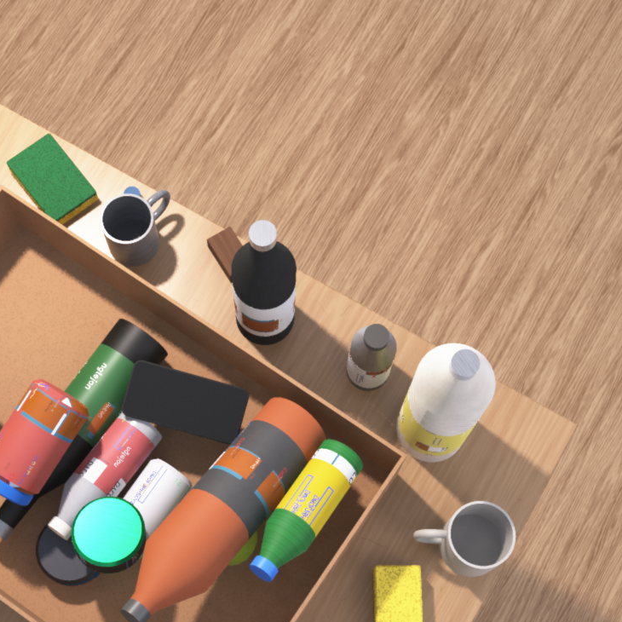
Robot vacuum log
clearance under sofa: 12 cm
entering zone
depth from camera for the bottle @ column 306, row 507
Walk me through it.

Physical size ≈ 5.5 cm
Edges: (283, 497), (323, 525)
Apparent size = √((323 - 283)² + (525 - 497)²) = 49 px
Focal length ≈ 1280 px
Distance from the camera = focal length × physical size / apparent size = 1280 × 5.5 / 49 = 143.7 cm
